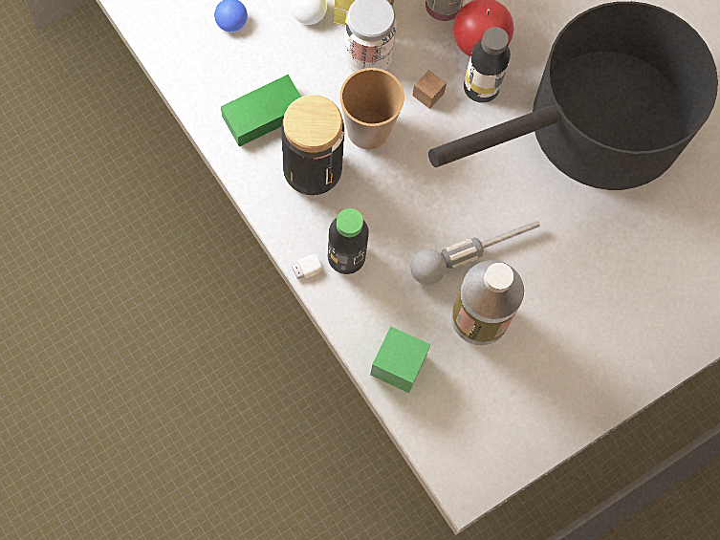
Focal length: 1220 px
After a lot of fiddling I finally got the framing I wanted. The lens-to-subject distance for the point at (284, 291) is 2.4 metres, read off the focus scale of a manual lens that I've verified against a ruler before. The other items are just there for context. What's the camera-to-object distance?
2.4 metres
